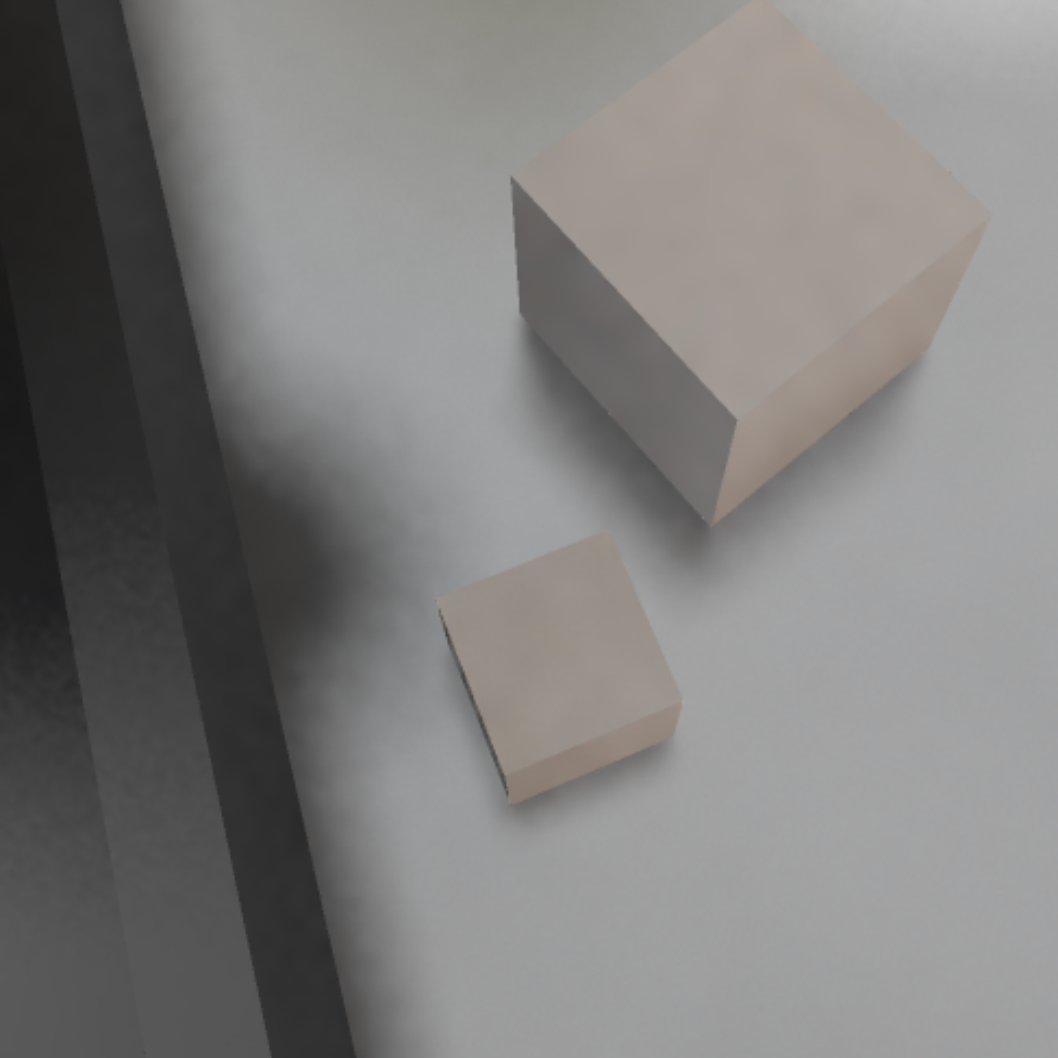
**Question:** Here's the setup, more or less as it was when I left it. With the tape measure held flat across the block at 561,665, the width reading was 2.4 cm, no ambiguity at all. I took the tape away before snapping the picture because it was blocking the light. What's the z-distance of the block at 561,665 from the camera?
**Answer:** Depth: 21.5 cm.

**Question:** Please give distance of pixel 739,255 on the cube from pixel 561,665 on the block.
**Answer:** It comes to 5.6 cm.

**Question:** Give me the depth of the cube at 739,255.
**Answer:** It's 21.7 cm away.

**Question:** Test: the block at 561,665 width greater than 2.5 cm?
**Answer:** nope

